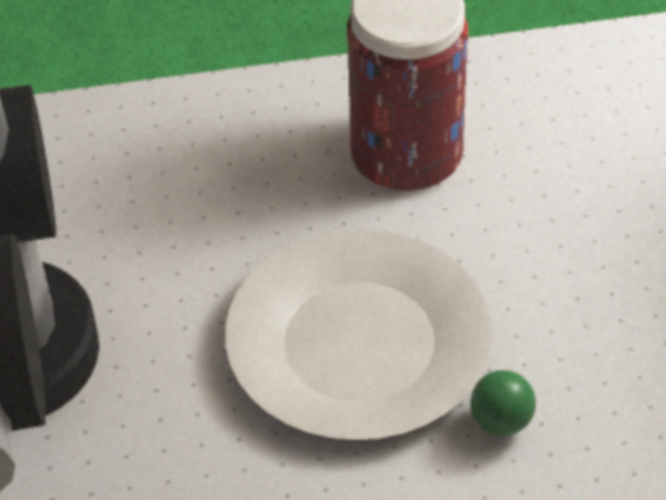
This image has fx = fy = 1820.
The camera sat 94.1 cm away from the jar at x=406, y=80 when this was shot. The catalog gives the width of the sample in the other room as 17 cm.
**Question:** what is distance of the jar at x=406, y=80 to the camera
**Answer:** 94.1 cm.

